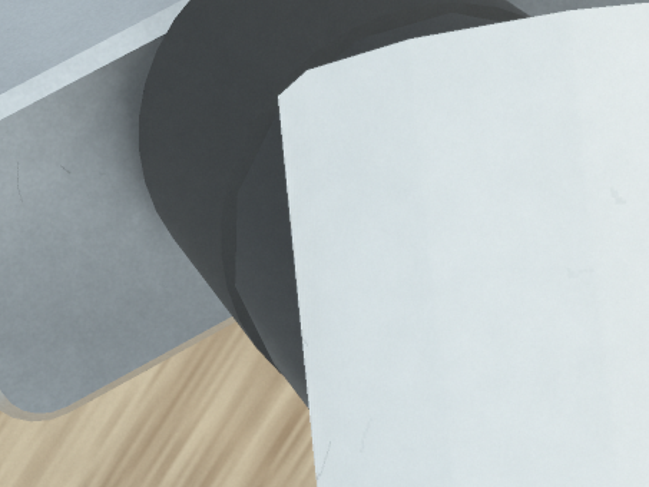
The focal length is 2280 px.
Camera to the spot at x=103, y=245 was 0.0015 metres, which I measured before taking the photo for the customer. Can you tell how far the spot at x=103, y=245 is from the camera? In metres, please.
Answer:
That 0.0015 metres doesn't fit this picture. I'd estimate 0.369 metres.
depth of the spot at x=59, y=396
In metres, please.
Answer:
0.376 metres
